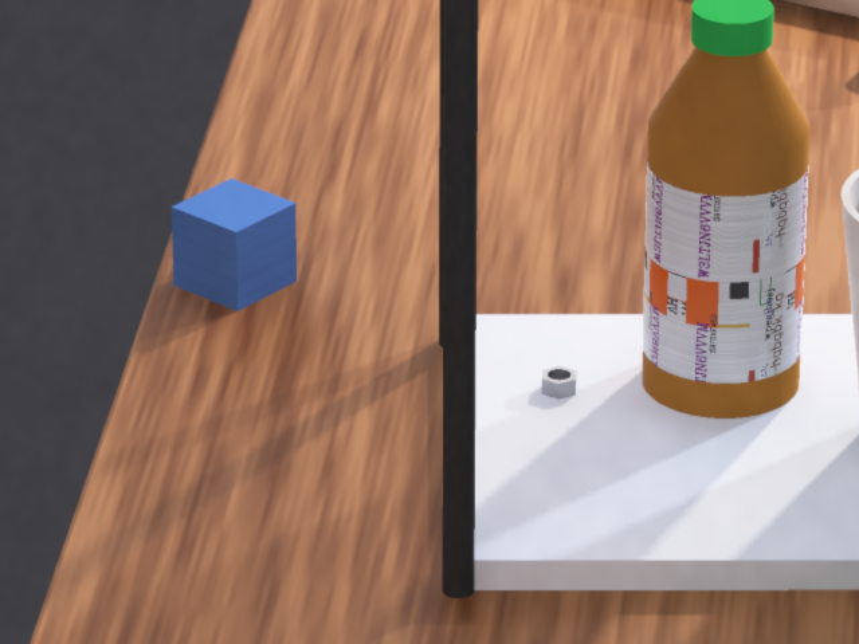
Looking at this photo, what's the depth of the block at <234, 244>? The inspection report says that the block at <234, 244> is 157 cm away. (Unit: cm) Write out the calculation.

Distance from the camera = 157.0 cm (given)
Answer: 157.0 cm
